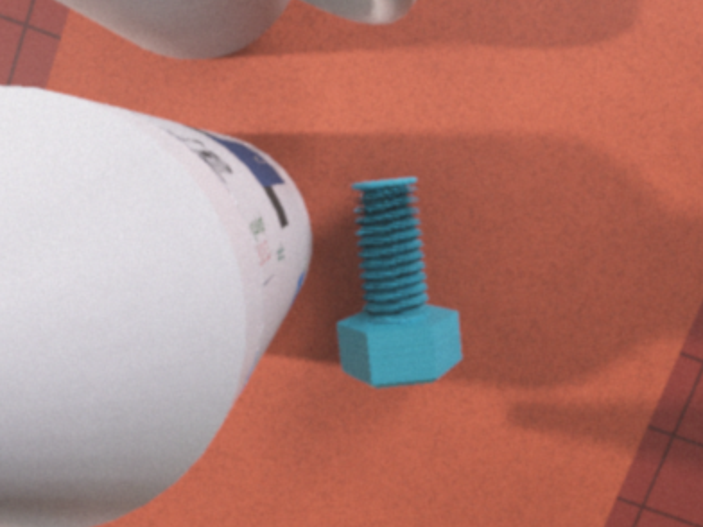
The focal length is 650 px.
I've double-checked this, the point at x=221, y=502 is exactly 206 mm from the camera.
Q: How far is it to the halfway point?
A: 103 mm
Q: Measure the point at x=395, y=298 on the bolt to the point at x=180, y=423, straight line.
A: 94 mm
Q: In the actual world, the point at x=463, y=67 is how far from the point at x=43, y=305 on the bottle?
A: 148 mm
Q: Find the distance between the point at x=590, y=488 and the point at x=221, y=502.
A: 116 mm
